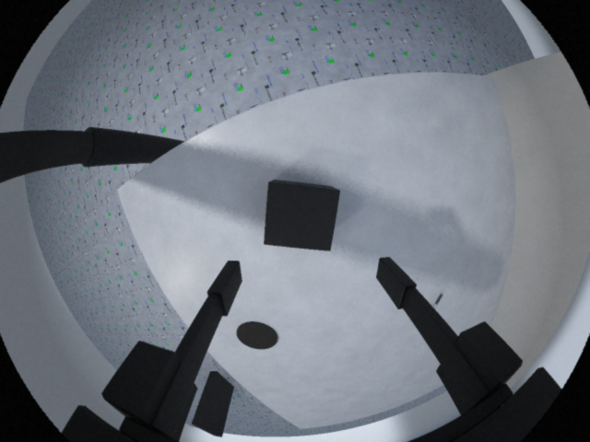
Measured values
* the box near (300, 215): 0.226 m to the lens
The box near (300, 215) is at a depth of 0.226 m.
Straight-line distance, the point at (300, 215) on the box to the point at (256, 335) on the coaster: 0.283 m.
